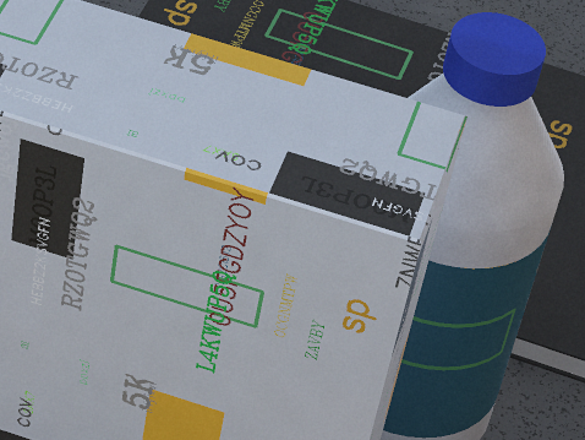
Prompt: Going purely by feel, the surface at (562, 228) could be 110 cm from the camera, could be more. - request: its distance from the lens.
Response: Looks like 89 cm.

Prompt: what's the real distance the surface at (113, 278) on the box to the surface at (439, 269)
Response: They're about 14.3 cm apart.

